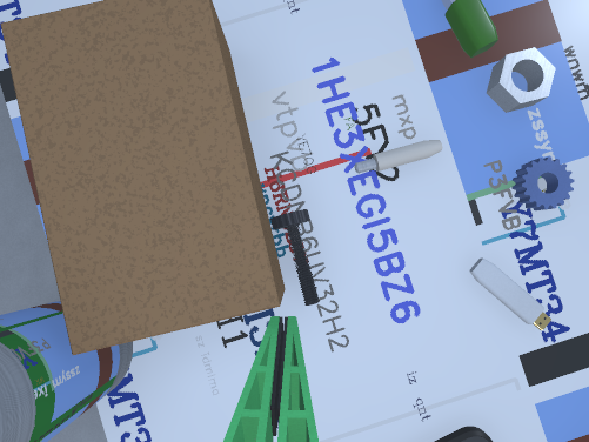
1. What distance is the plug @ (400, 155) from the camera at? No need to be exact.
0.19 m.
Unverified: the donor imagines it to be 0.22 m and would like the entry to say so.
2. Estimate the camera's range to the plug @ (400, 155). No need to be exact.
0.19 m.
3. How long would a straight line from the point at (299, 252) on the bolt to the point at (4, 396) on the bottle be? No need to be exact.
0.12 m.
